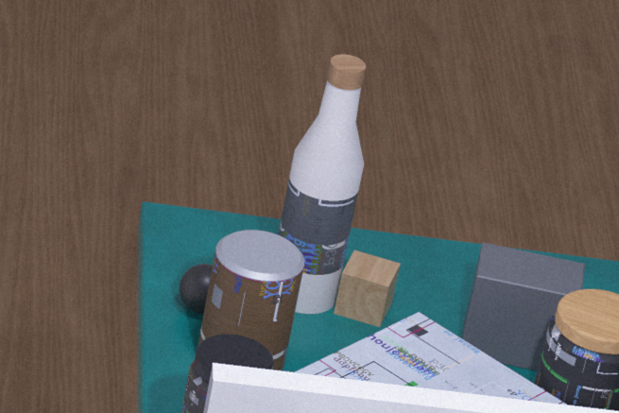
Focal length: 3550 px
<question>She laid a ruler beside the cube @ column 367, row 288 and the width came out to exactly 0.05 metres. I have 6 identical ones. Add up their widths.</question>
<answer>0.3 metres</answer>
